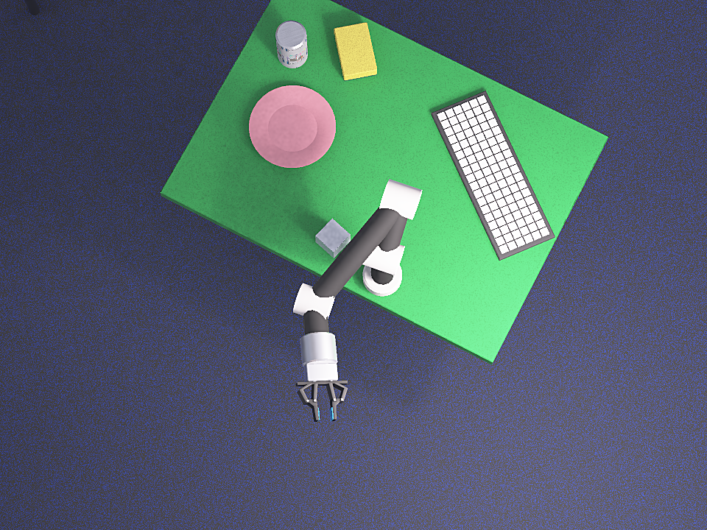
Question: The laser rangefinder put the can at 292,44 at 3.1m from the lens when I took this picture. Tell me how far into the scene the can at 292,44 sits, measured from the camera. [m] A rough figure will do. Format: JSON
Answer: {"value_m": 3.1}

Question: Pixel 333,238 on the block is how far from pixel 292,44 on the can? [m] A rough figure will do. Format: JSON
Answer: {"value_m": 0.3}

